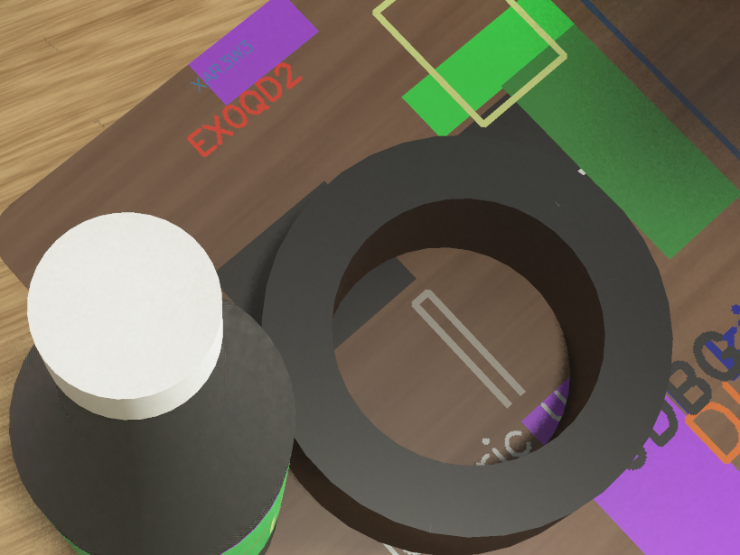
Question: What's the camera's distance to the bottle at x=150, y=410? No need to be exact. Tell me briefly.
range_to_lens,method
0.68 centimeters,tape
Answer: About 26 centimeters, going by the photo. Is 0.68 centimeters a typo?

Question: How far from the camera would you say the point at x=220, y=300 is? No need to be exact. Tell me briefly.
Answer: Maybe 25 centimeters.

